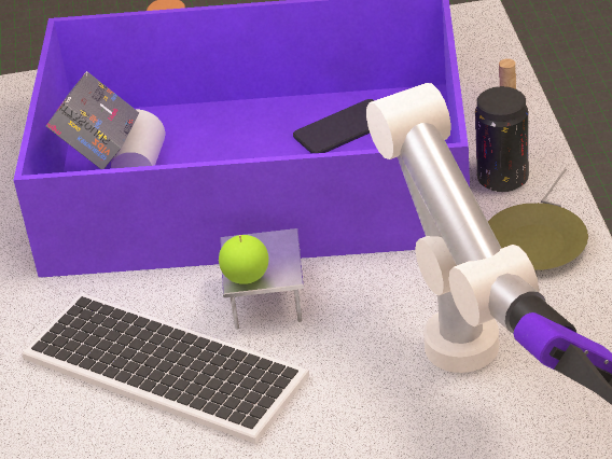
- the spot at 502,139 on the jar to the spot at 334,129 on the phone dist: 0.31 m
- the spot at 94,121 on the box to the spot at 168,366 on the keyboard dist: 0.36 m
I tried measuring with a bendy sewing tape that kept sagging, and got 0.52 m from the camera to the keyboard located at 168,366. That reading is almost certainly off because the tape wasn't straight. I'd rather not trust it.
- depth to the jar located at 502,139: 2.31 m
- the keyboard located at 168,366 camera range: 2.13 m
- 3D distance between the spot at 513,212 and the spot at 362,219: 0.22 m
